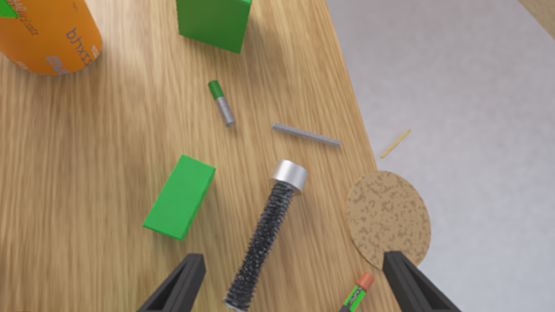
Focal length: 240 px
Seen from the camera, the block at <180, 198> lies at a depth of 6.4 inches.
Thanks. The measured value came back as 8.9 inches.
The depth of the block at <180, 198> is 8.9 inches.
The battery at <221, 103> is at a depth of 11.9 inches.
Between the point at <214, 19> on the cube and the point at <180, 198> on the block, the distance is 8.6 inches.
